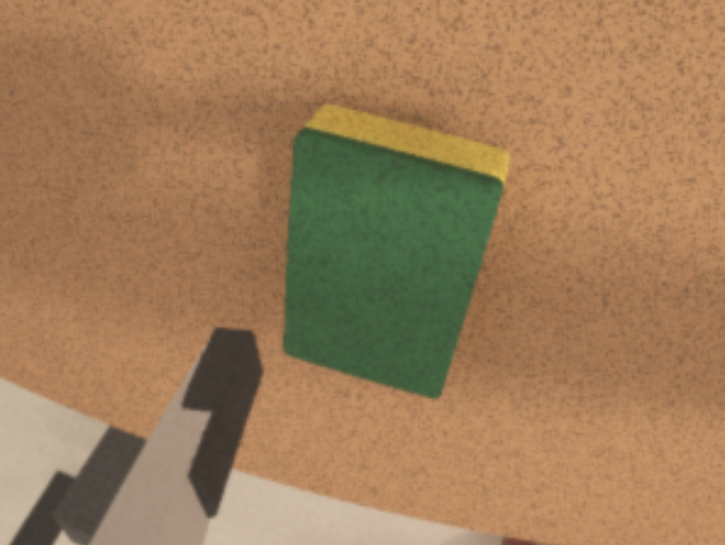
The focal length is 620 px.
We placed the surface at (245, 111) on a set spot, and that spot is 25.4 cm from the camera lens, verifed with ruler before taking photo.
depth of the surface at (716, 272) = 23.2 cm
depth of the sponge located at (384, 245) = 23.5 cm
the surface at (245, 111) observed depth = 25.4 cm
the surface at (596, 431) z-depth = 31.1 cm
